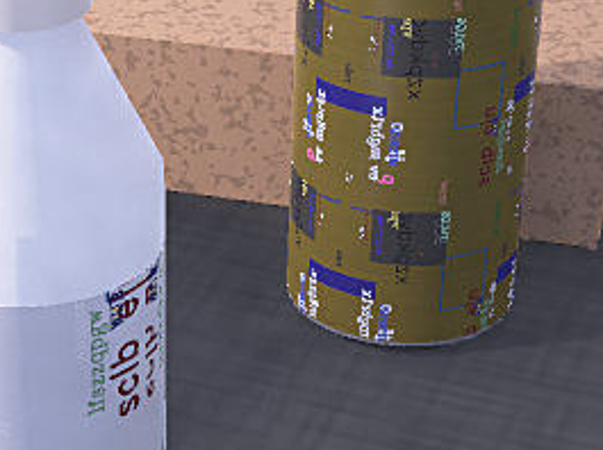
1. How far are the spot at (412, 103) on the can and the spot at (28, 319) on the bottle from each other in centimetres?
16.3
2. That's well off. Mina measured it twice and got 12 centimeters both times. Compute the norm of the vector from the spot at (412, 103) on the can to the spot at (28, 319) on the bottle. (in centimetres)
12
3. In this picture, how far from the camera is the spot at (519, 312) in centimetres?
41
